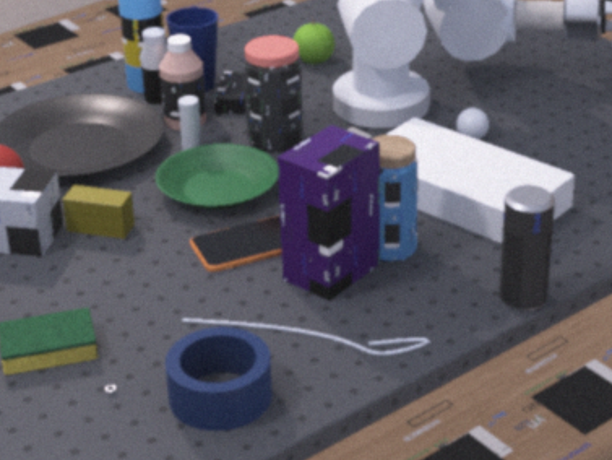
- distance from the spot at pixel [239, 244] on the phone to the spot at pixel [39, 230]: 23 centimetres
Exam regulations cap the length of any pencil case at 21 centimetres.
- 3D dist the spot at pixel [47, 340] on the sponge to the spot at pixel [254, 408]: 24 centimetres
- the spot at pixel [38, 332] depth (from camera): 141 centimetres
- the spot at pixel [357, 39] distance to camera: 176 centimetres
